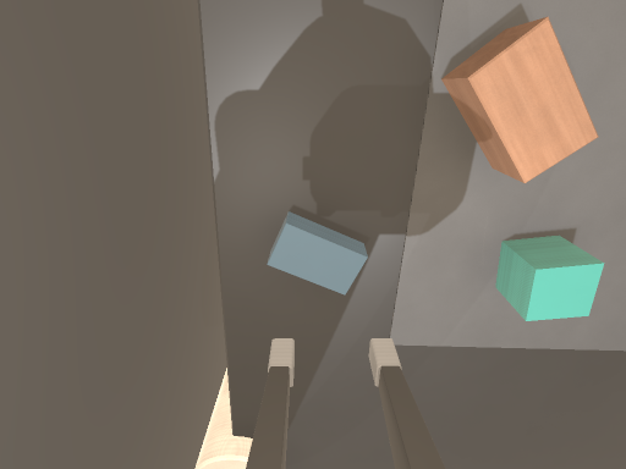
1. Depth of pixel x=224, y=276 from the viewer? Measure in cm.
25.9 centimetres from the camera.
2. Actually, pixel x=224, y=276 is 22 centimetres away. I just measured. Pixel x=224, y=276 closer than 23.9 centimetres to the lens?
yep
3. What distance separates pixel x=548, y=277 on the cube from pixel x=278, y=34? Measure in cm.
19 centimetres
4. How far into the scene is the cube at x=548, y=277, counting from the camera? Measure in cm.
17.5 centimetres.
